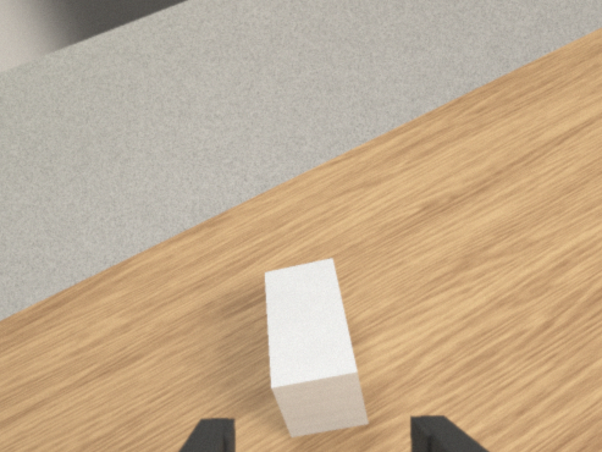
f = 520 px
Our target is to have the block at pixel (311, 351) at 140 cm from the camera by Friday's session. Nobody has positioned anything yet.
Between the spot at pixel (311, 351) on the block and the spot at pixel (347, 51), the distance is 267.3 cm.
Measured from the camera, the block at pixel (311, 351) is 26.2 cm away.
